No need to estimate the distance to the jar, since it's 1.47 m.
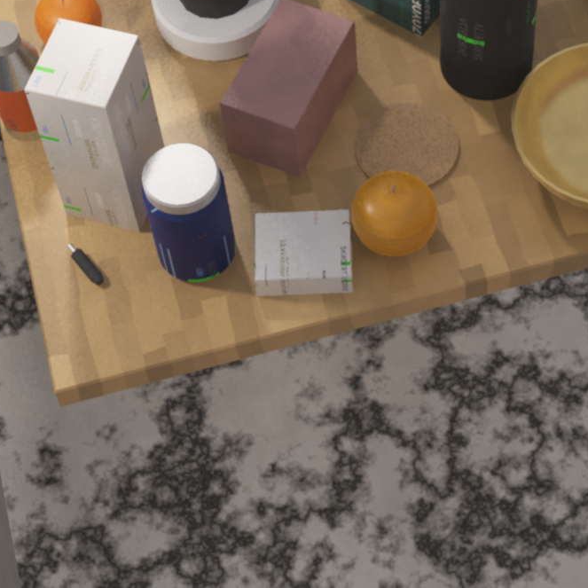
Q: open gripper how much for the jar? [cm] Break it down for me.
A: Distance from the camera ≈ 147.0 cm (from the question)
Edge pixels: (149, 220), (228, 204)
Apparent span = √((228 - 149)² + (220 - 204)²) = 81 px
Focal length ≈ 1750 px
Real span = distance from the camera × apparent span / focal length = 147.0 × 81 / 1750 = 6.8 cm
